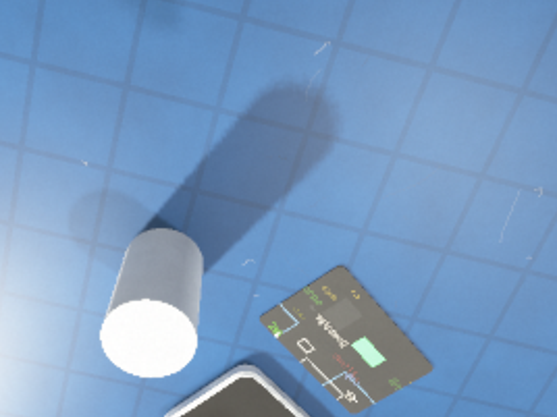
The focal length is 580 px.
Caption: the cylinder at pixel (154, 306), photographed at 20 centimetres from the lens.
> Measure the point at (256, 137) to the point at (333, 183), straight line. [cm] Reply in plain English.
Taking depth into account, the point at (256, 137) and the point at (333, 183) are 3.7 centimetres apart.
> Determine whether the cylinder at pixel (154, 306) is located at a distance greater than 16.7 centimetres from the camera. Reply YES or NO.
YES
